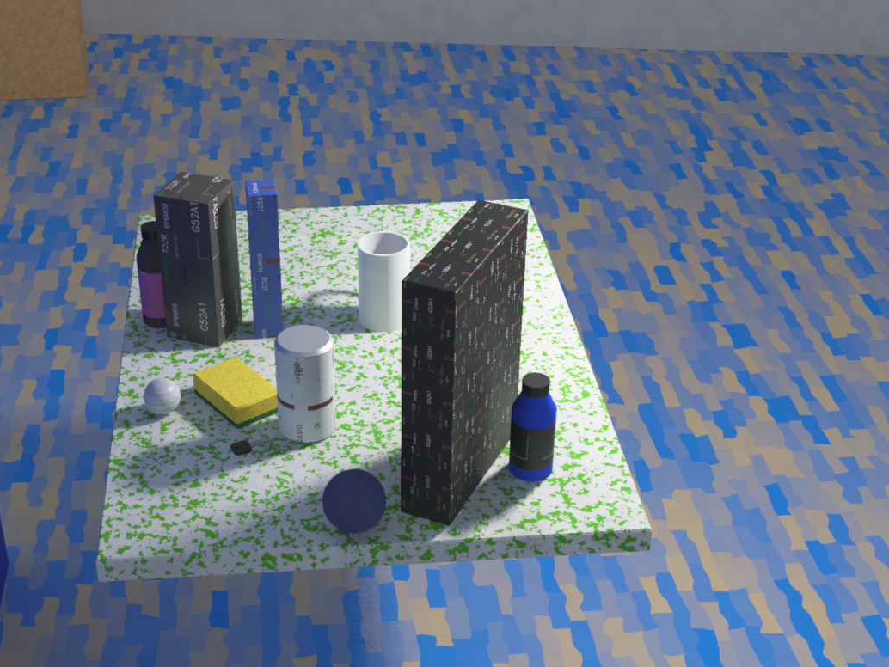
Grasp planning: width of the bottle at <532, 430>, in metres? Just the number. 0.05
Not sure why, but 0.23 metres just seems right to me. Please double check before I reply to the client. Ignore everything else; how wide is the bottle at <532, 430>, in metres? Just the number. 0.05
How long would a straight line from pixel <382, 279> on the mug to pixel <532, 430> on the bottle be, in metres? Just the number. 0.36
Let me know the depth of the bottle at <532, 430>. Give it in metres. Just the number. 1.57
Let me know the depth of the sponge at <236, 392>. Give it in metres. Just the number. 1.71
